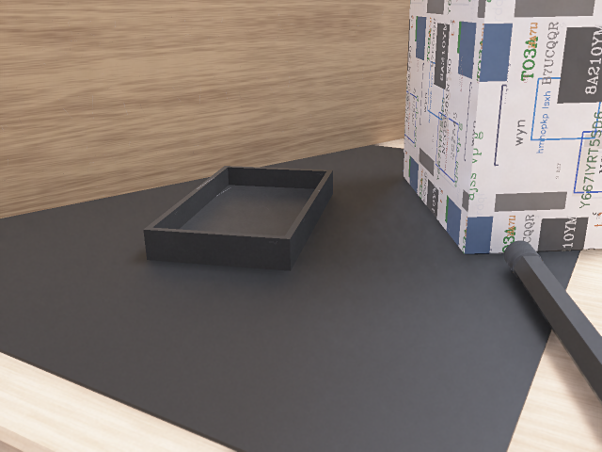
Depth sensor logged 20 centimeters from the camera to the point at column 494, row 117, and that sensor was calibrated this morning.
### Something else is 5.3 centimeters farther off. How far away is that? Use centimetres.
25.3 centimeters

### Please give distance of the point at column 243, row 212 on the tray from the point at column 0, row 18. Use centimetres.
12.5 centimeters

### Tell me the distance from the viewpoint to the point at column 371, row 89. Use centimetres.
37 centimeters

